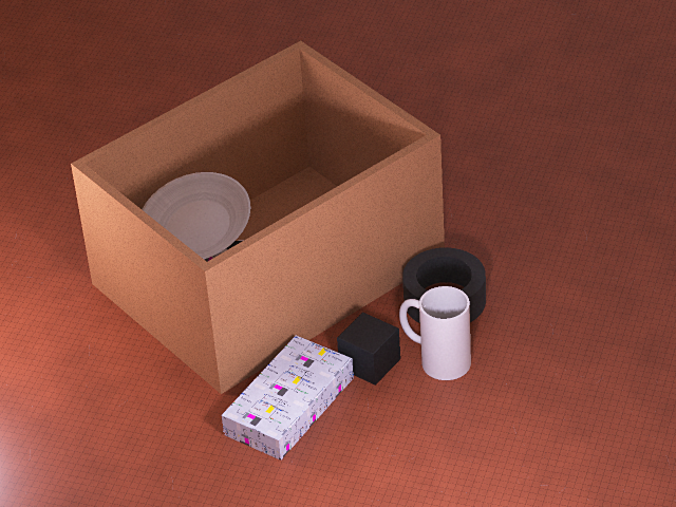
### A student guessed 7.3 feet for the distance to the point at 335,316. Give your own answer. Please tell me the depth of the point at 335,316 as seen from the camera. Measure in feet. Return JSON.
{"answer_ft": 10}

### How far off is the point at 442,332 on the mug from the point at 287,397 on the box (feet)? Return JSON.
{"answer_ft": 0.7}

